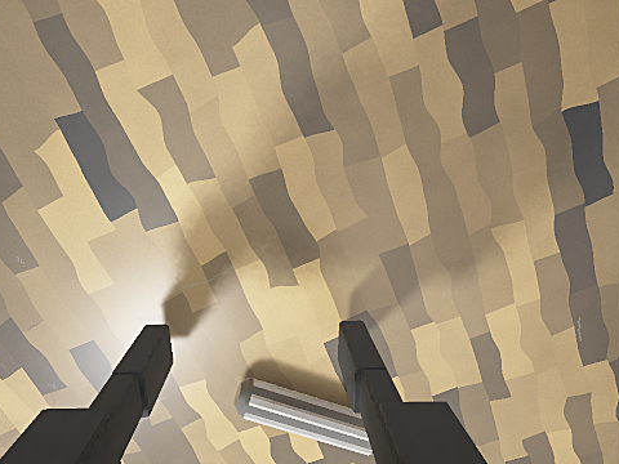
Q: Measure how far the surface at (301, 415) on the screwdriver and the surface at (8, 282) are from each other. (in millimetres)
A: 145 mm.
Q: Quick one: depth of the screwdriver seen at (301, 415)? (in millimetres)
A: 140 mm.
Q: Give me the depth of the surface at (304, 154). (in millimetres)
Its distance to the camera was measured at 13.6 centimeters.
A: 136 mm.
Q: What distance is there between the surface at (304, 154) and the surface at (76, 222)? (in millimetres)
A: 109 mm.
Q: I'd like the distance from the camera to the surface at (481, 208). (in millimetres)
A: 153 mm.
